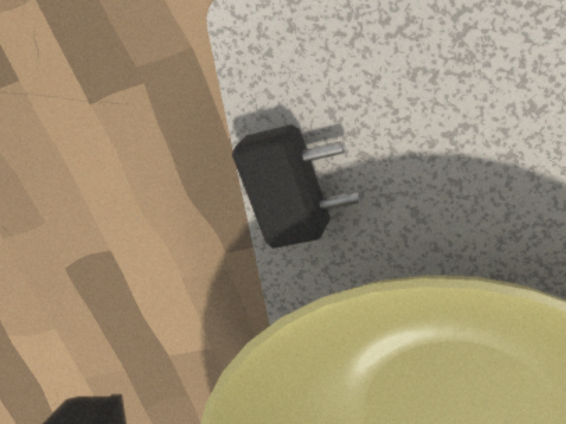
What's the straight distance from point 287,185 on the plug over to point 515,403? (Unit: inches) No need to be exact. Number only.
5
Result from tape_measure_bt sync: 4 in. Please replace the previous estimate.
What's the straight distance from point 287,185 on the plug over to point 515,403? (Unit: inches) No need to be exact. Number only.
4
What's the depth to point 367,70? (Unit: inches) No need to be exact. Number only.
8
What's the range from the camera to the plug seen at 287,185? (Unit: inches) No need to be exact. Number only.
8
